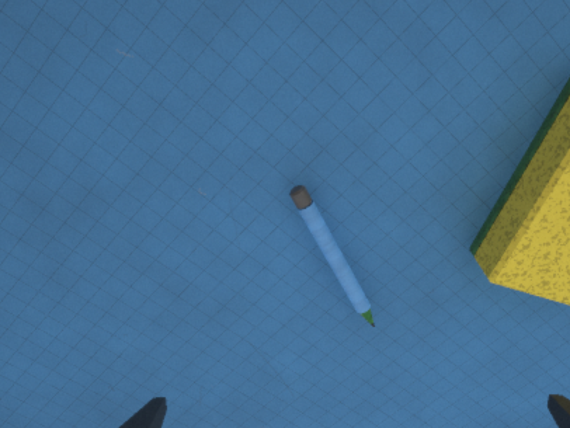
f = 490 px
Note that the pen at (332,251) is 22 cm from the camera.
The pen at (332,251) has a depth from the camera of 22 cm.
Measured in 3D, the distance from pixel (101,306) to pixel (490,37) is 21.2 cm.
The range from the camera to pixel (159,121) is 20 cm.
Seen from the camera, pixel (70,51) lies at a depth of 18.7 cm.
